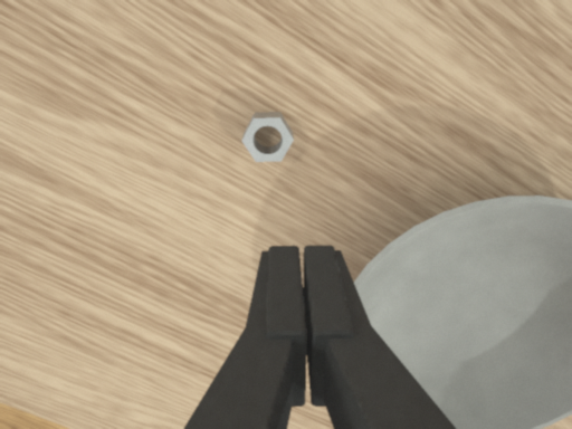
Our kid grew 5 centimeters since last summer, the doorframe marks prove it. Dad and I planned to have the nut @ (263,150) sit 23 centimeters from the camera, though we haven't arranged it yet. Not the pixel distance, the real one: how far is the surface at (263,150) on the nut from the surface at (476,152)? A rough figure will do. about 10 centimeters
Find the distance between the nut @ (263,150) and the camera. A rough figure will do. about 21 centimeters
